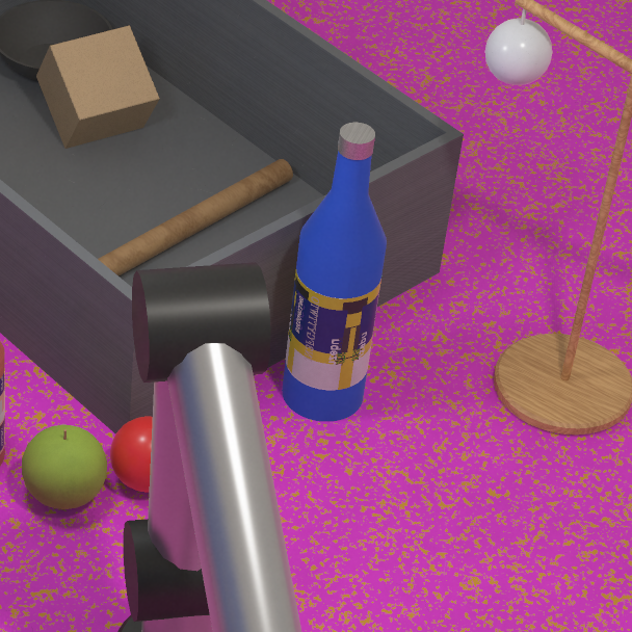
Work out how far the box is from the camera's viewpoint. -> 2.31 m.
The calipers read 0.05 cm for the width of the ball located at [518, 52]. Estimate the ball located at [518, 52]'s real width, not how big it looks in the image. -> Roughly 0.05 m. The 0.05 cm figure must have the wrong number or unit.
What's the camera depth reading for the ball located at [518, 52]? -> 1.92 m.
